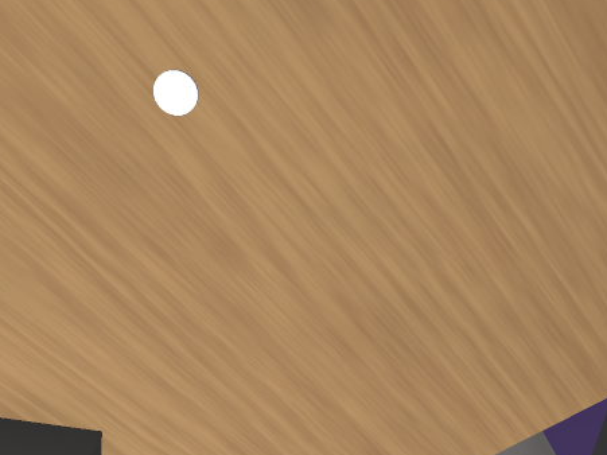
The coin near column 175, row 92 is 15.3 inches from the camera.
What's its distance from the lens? 15.3 inches.
